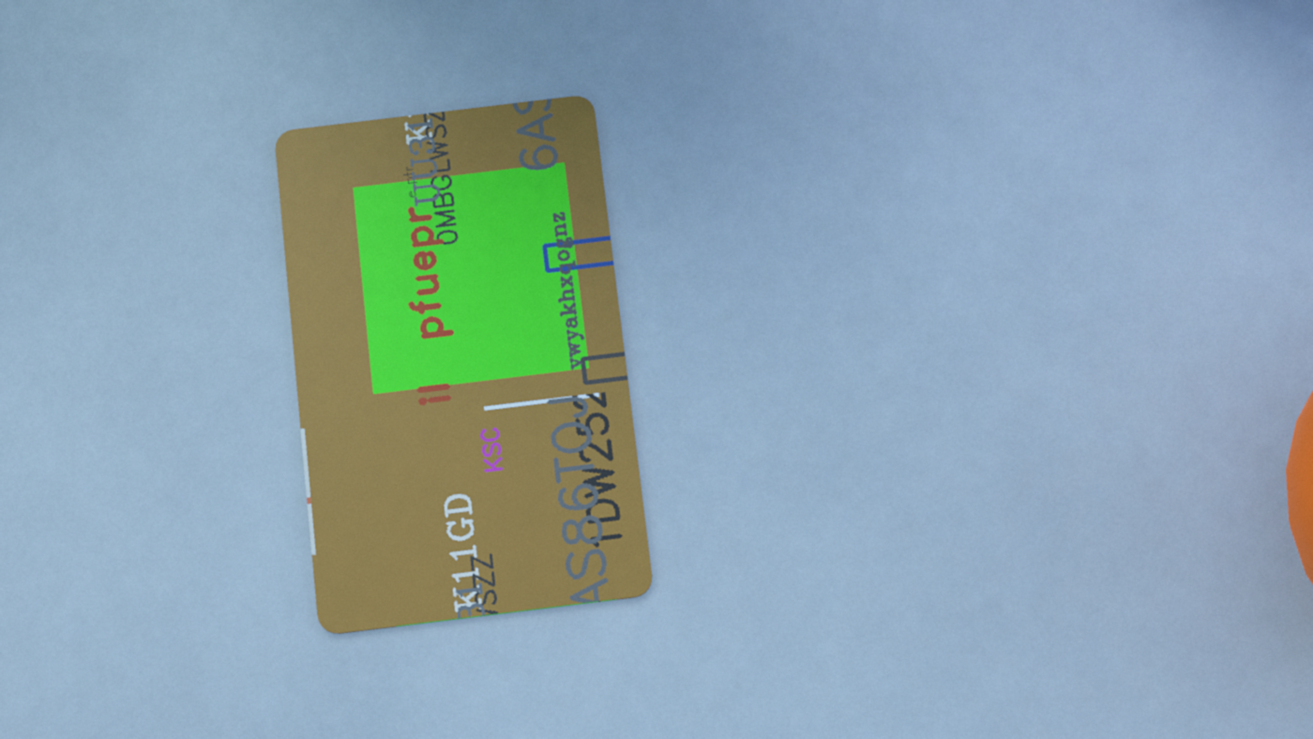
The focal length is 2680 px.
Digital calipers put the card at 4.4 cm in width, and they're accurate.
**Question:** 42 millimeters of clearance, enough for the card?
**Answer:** Nope

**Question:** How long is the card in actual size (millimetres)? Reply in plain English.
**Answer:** 70 millimeters end to end.

